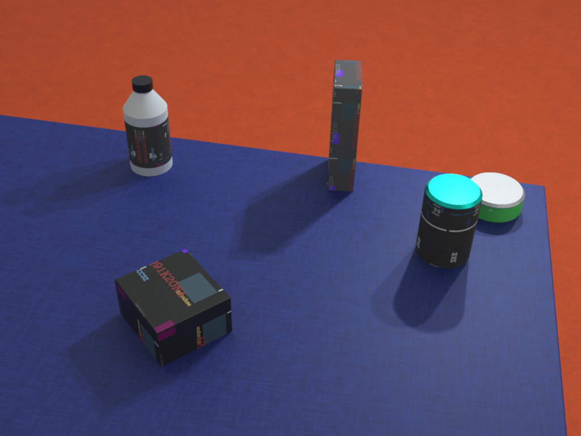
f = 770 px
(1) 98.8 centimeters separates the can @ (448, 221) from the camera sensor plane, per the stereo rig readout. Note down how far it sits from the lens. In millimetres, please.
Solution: 988 millimetres.
